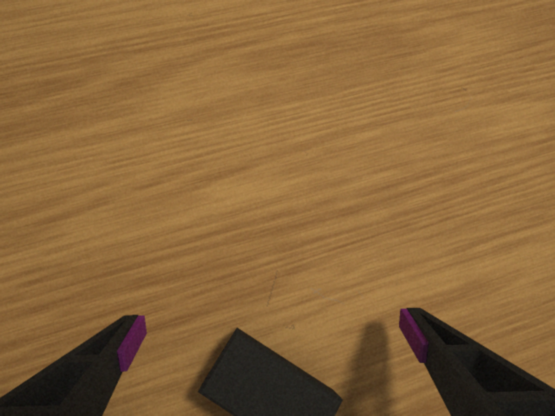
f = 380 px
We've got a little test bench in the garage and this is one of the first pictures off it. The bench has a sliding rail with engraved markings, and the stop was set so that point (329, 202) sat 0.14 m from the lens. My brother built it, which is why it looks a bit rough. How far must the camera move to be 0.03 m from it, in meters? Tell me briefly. That comes to 0.11 m.
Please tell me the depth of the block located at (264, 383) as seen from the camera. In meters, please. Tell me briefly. The depth of the block located at (264, 383) is 0.109 m.
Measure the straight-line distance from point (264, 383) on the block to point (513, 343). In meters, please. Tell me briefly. Measured in 3D, the distance from point (264, 383) on the block to point (513, 343) is 0.09 m.
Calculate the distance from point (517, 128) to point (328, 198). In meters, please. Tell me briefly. The vector from point (517, 128) to point (328, 198) has a length of 0.085 m.
